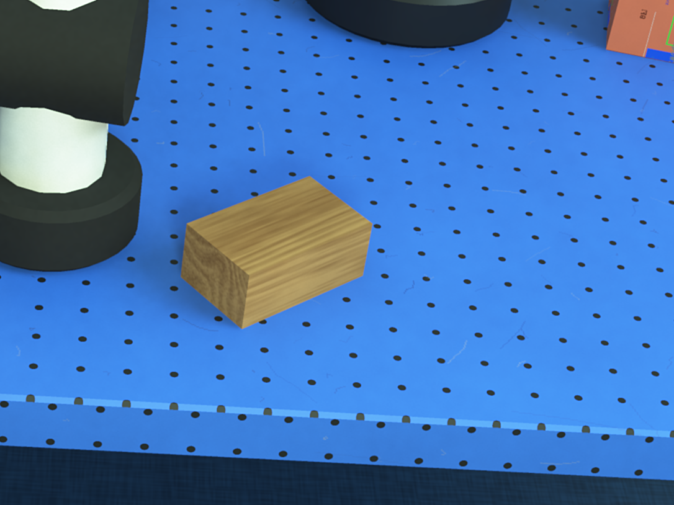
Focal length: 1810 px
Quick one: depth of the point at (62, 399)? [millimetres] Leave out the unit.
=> 774
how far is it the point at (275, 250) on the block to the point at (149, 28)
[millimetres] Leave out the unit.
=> 255
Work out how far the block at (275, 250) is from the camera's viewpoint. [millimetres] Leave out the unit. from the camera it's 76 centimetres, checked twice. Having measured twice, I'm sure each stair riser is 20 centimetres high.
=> 760
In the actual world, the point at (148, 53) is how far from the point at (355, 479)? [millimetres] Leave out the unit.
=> 681
